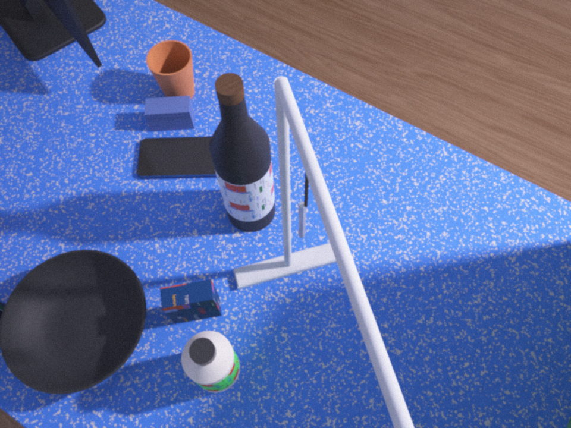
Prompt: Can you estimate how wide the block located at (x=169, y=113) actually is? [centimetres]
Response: Roughly 5.4 cm.

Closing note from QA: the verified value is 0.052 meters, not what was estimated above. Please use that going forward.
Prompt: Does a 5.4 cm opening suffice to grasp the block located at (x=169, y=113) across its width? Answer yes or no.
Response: Yes.

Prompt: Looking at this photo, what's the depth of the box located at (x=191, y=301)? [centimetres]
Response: Roughly 63.2 cm.

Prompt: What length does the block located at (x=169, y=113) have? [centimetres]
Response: Roughly 7.6 cm.

